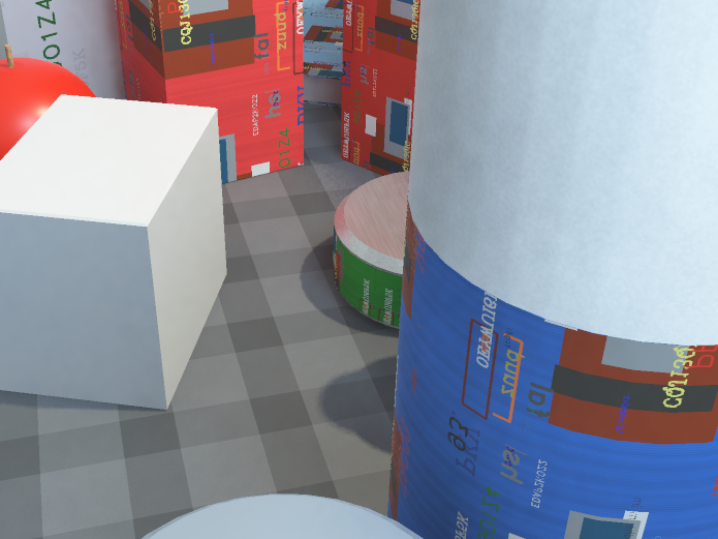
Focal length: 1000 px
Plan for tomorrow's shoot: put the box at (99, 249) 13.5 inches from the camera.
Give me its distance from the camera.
roughly 13.1 inches

